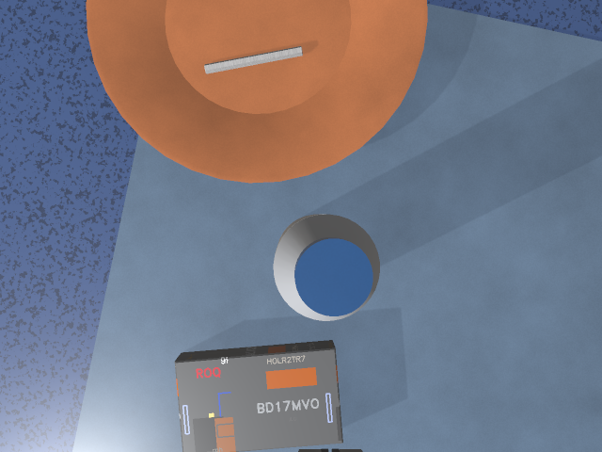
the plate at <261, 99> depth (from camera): 12.7 inches.
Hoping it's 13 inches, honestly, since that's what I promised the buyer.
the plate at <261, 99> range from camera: 12.7 inches.
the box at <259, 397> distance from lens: 12.1 inches.
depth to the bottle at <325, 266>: 8.1 inches.
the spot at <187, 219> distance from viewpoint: 12.8 inches.
